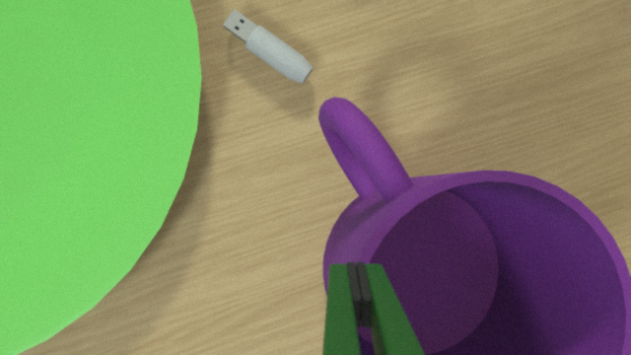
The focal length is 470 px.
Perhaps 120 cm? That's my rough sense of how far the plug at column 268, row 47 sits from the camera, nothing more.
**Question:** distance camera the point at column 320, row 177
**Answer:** approx. 20.4 cm

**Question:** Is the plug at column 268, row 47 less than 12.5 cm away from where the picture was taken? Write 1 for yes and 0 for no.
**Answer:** 0

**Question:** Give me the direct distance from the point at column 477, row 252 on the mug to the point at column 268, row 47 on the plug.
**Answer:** approx. 12.3 cm

